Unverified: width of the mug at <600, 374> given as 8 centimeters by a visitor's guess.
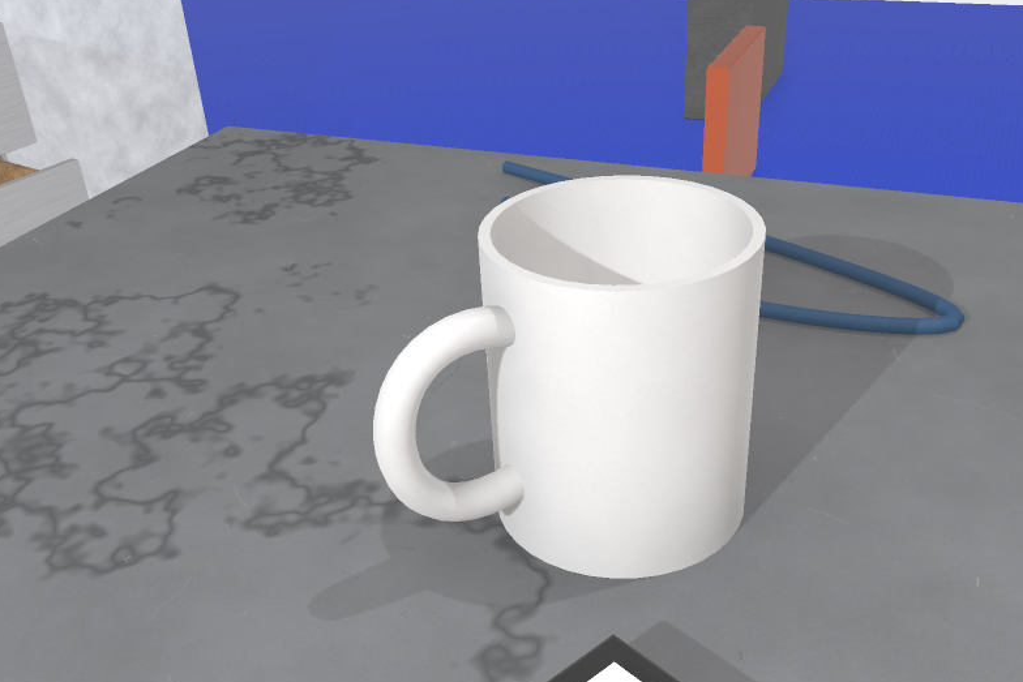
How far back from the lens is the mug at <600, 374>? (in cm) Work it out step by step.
True size ≈ 8.9 cm
Endpoints: (396, 358), (751, 386)
Size in the image = √((751 − 396)² + (386 − 358)²) = 356 px
Focal length ≈ 1080 px
Distance from the camera = focal length × true size / size in the image = 1080 × 8.9 / 356 = 27.0 cm
